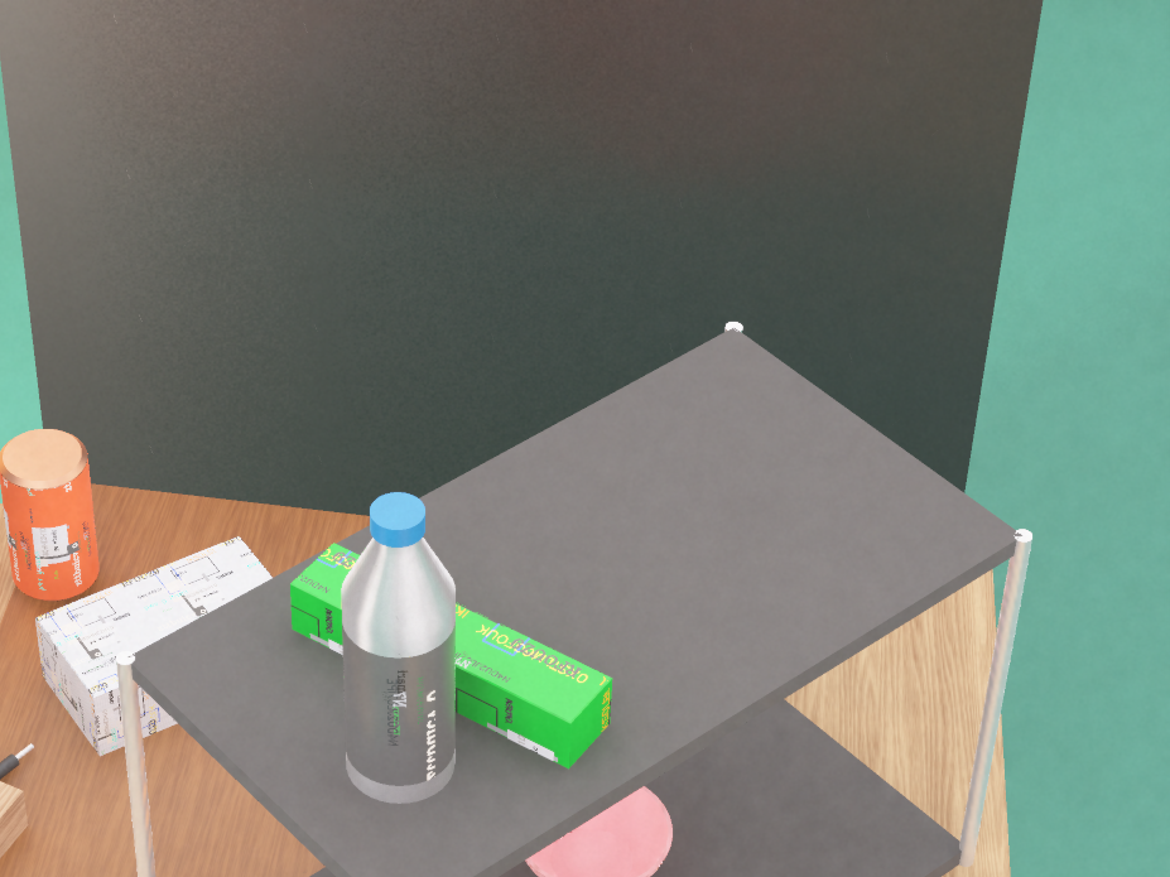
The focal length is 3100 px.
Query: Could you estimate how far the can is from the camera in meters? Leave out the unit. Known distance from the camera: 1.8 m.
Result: 1.8
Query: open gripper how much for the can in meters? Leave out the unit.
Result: 0.05
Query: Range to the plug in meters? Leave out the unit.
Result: 1.75
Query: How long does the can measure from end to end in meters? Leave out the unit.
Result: 0.1
